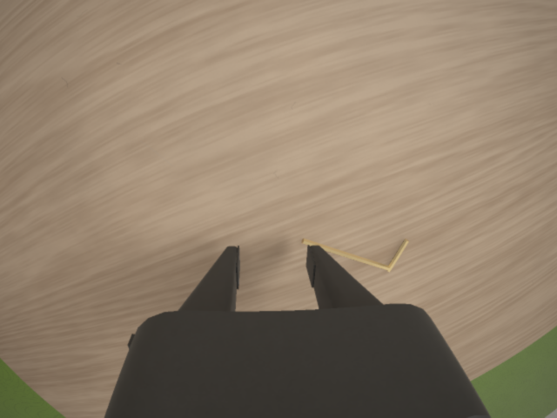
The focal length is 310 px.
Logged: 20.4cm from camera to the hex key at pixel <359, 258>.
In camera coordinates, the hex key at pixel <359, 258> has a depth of 20.4cm.
